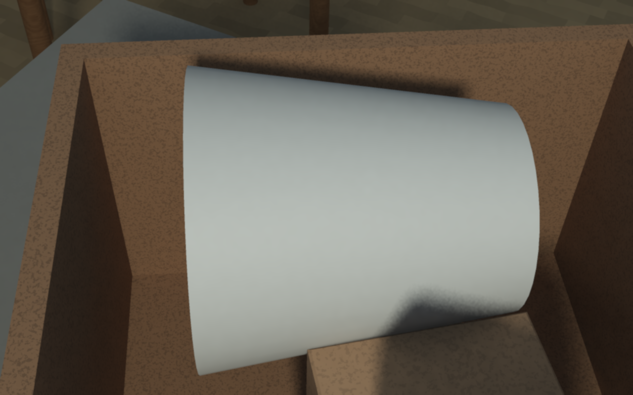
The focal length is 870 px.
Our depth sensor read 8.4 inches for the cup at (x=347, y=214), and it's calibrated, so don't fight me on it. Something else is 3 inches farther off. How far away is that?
11.4 inches.
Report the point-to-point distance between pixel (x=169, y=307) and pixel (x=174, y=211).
Roughly 1.7 inches.
